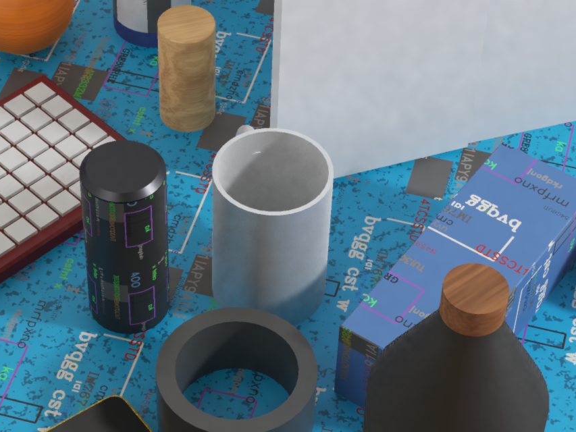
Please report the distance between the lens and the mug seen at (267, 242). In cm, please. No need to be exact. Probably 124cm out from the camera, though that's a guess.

That's 112cm.

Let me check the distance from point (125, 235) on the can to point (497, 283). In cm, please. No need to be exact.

Looks like 35cm.

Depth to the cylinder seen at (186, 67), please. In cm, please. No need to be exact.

Estimated at 126cm.

